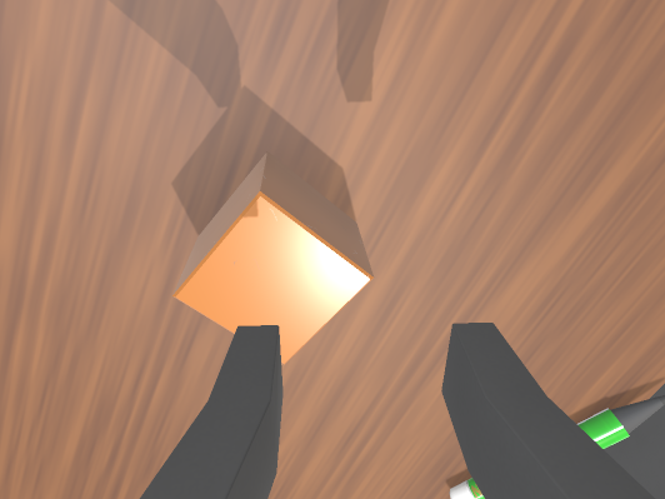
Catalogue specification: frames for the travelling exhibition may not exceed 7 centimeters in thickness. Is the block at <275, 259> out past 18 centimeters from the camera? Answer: no
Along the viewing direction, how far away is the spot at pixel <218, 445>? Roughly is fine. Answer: 7 centimeters
